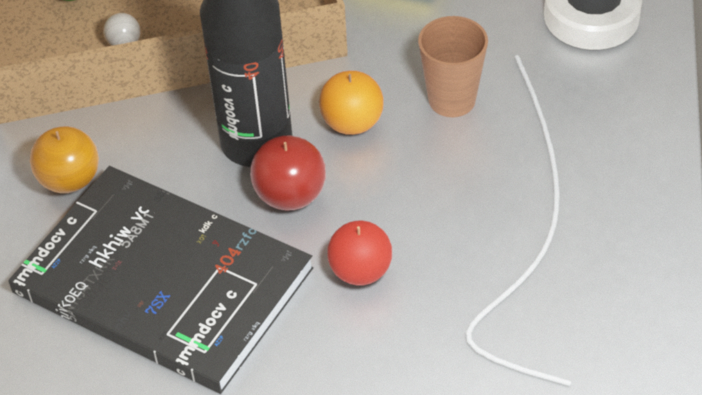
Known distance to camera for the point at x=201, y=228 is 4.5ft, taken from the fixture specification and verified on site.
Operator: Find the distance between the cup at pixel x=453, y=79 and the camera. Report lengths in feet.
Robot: 4.7ft
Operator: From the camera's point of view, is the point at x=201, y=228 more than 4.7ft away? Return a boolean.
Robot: false
